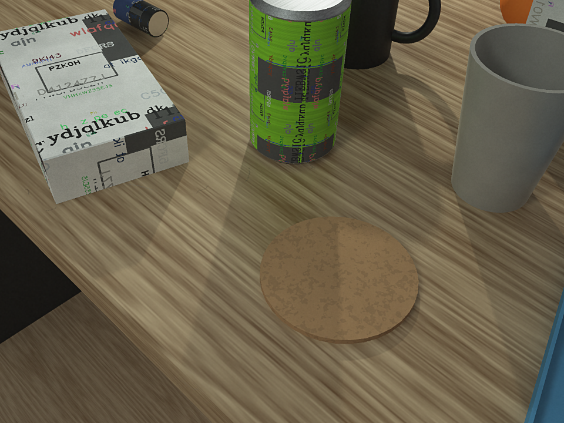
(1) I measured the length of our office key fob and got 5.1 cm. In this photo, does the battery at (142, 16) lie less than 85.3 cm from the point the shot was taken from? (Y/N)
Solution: Y.
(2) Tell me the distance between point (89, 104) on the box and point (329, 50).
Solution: Roughly 17.4 cm.
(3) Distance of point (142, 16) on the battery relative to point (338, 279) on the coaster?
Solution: Around 33.2 cm, point to point.
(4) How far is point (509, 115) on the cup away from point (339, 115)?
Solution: About 16.6 cm.
